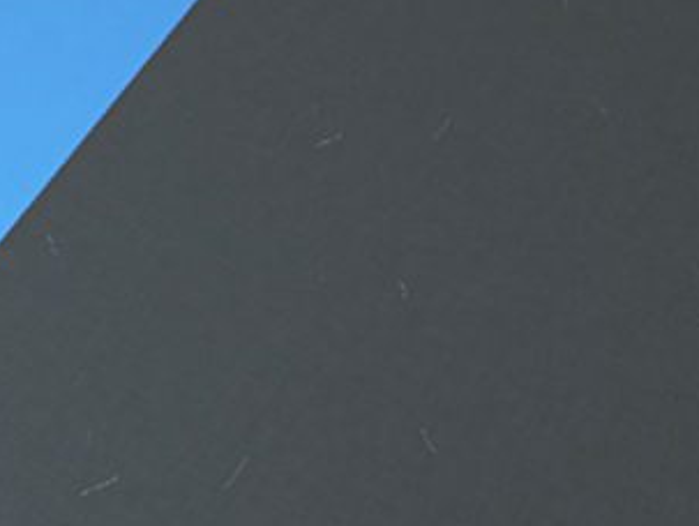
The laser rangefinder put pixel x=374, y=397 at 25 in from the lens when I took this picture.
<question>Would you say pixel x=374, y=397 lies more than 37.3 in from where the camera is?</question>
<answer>Nope</answer>
